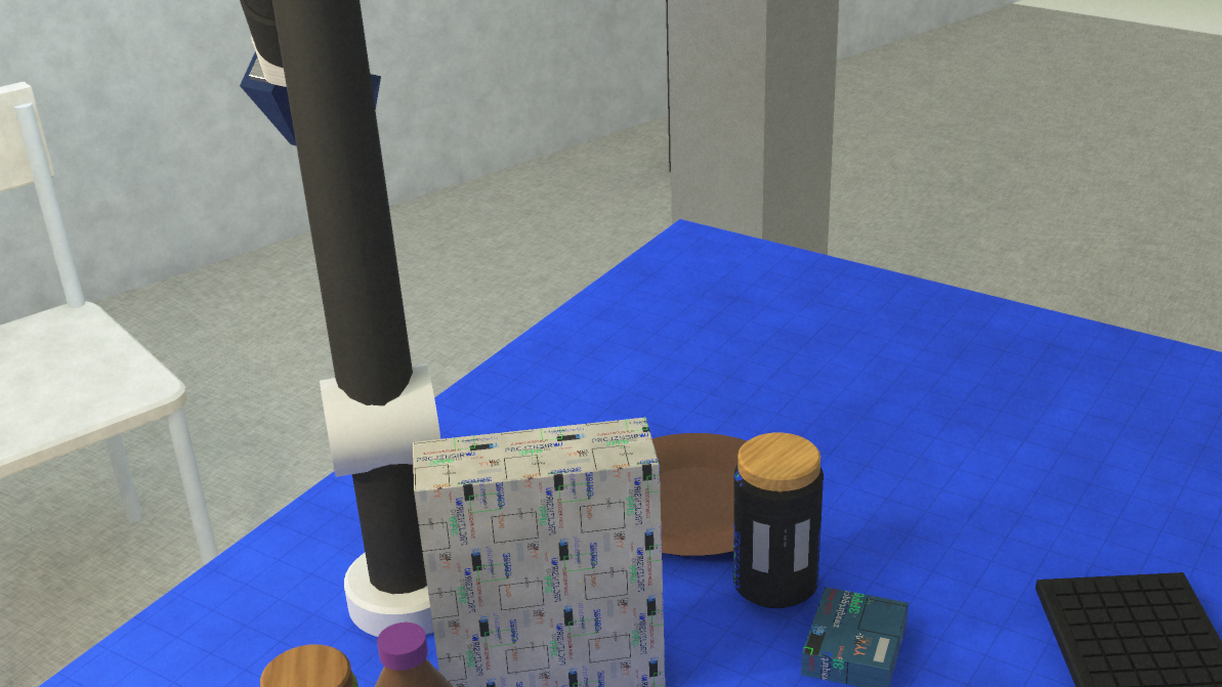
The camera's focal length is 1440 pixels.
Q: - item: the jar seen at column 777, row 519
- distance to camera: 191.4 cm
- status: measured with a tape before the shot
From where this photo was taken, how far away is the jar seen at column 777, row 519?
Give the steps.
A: Distance from the camera = 191.4 cm (from the question)
Answer: 191.4 cm
